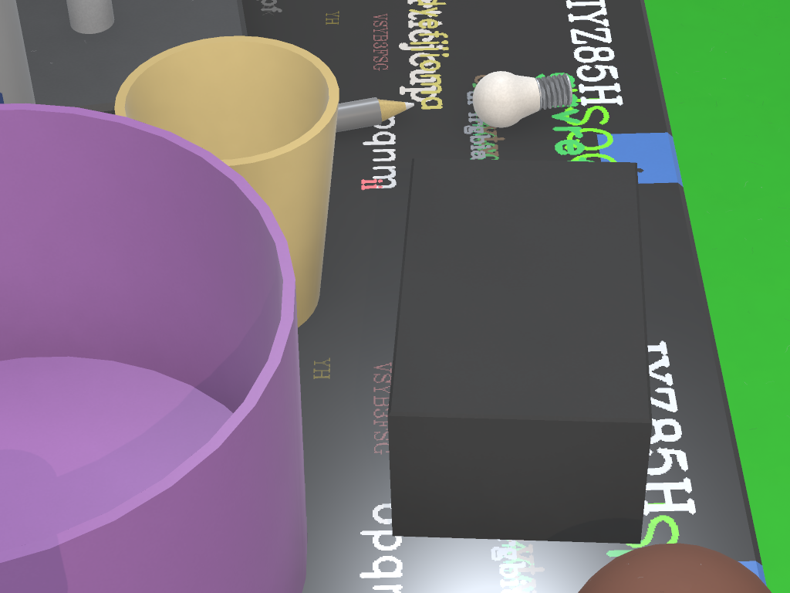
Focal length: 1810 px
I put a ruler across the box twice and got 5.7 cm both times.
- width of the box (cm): 5.7
